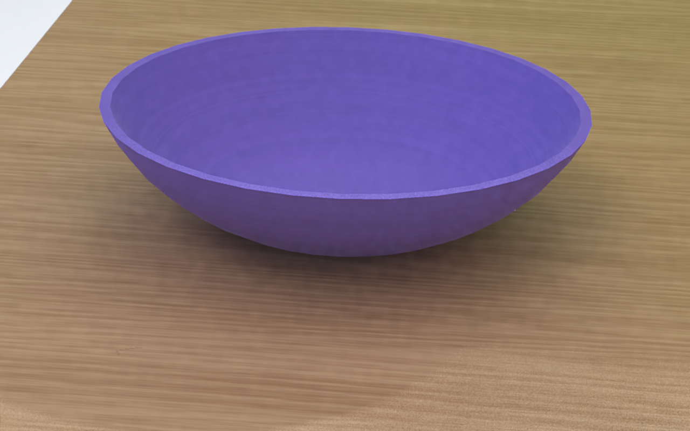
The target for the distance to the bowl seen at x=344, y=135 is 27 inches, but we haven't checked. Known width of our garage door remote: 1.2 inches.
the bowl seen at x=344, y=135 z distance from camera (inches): 19.8
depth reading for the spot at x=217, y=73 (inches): 19.6
